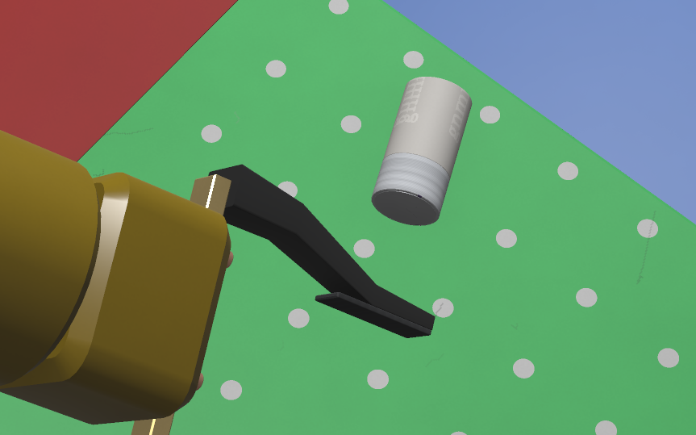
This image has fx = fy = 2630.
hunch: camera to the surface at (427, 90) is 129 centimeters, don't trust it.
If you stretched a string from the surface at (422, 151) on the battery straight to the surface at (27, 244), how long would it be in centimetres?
Roughly 33 centimeters
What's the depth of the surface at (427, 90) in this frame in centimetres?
Roughly 98 centimeters
